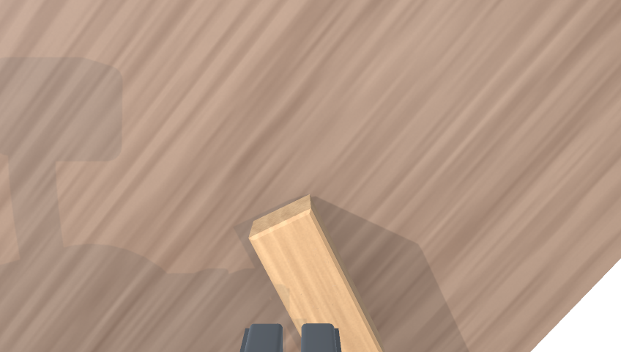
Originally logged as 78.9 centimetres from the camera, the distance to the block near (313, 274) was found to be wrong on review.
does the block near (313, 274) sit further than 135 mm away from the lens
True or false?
True.
